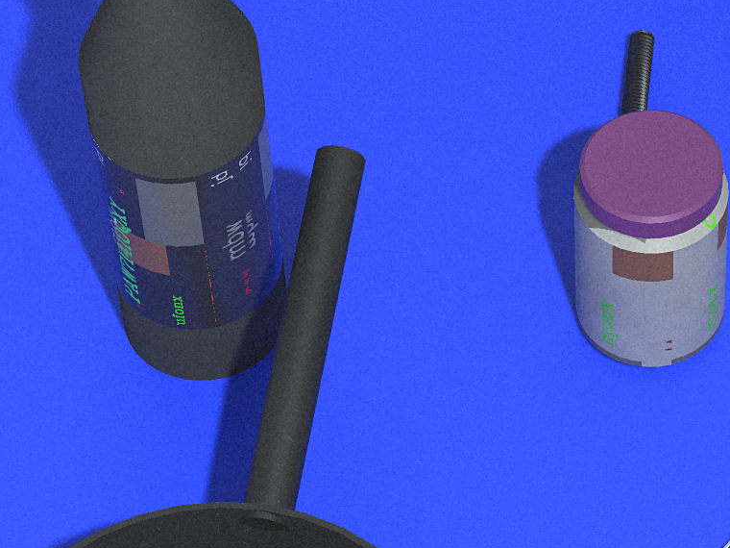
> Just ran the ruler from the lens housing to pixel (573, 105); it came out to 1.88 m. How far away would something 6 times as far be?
That would be 11.28 m.
